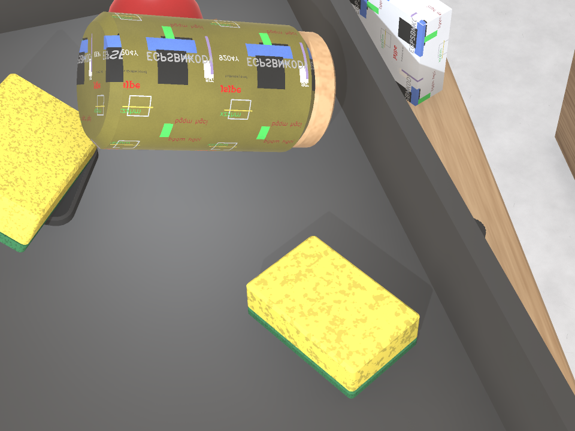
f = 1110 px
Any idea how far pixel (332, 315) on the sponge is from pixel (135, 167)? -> about 19.5 centimeters
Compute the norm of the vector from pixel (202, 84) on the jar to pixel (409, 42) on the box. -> about 16.4 centimeters
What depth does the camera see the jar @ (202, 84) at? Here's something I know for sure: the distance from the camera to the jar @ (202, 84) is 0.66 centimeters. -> 0.66 centimeters can't be right. It looks like about 65.8 centimeters.
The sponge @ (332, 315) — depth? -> about 62 centimeters
